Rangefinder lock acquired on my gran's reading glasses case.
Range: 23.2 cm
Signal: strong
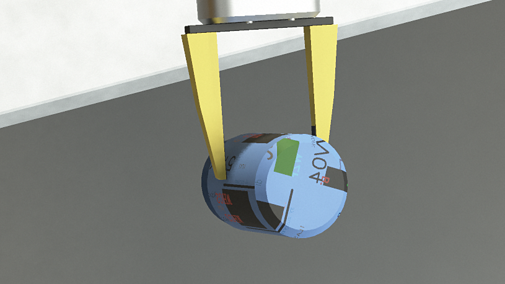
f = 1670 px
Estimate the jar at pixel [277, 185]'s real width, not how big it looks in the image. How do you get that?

Depth ≈ 118.7 cm
Edges: (273, 234), (275, 133)
Apparent span = √((275 − 273)² + (234 − 133)²) = 101 px
Actual span = depth × apparent span / focal length = 118.7 × 101 / 1670 = 7.2 cm
